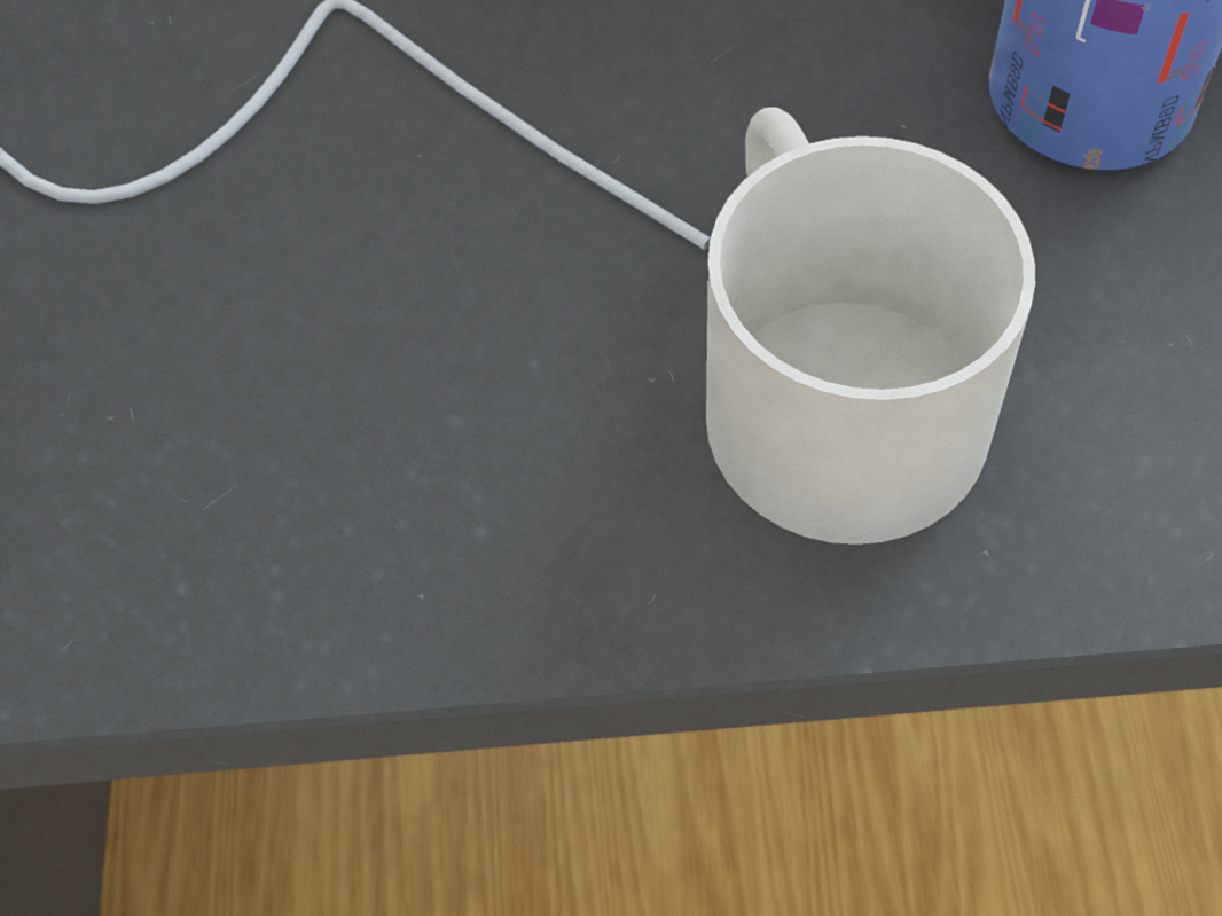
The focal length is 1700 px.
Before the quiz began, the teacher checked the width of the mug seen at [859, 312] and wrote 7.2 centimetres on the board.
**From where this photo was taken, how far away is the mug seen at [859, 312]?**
about 46.8 centimetres

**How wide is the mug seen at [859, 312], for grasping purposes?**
7.2 centimetres

